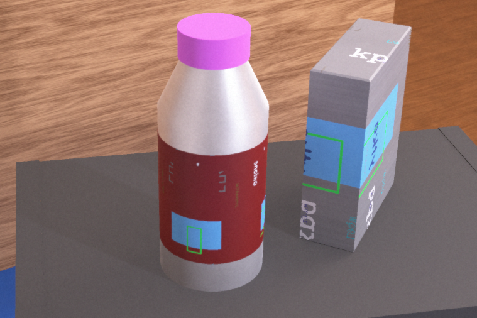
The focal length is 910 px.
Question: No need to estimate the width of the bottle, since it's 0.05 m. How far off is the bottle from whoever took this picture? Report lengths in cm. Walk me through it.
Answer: Actual span ≈ 5.0 cm (as stated)
Edge pixels: (158, 152), (266, 152)
Span in pixels = 266 - 158 = 108 px
Depth = focal length * actual span / span in pixels = 910 * 5.0 / 108 = 42.1 cm
